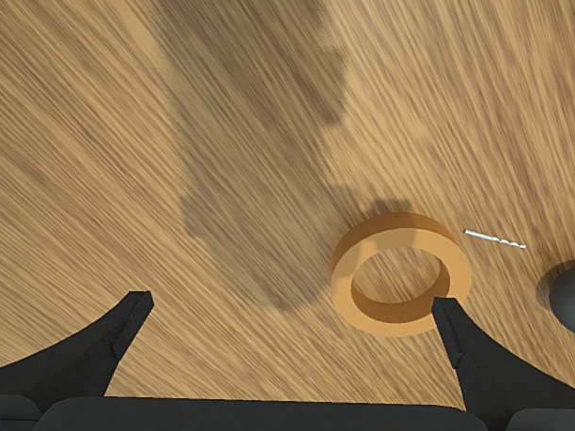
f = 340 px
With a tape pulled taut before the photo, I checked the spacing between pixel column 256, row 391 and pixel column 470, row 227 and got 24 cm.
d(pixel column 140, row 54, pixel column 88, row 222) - 12.1 cm.
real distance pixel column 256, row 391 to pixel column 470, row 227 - 24 cm.
